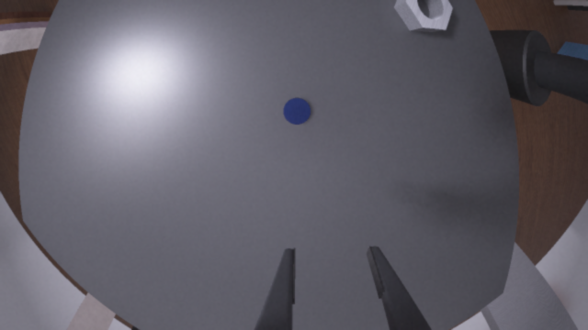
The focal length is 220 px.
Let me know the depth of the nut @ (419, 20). 11.3 cm.
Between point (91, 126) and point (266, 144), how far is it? 19.8 cm.
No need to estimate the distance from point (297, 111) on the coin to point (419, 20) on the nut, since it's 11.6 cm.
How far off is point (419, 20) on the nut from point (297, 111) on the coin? 11.6 cm.
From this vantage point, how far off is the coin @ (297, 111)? 16.1 cm.
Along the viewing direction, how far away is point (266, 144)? 17.5 cm.
